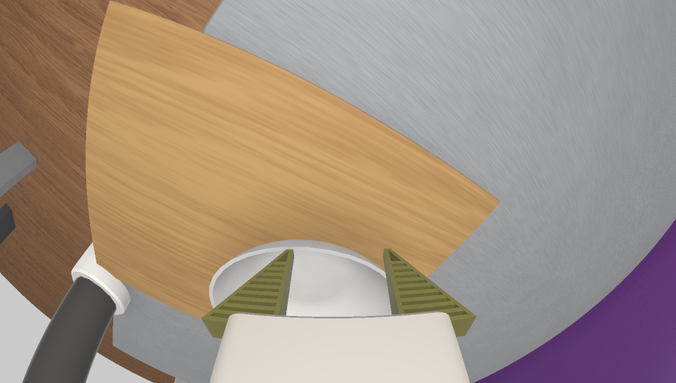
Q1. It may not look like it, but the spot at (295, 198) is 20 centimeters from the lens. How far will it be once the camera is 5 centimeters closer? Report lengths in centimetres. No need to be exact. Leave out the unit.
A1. 15

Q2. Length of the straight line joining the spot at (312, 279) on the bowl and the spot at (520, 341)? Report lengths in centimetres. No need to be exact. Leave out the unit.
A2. 47

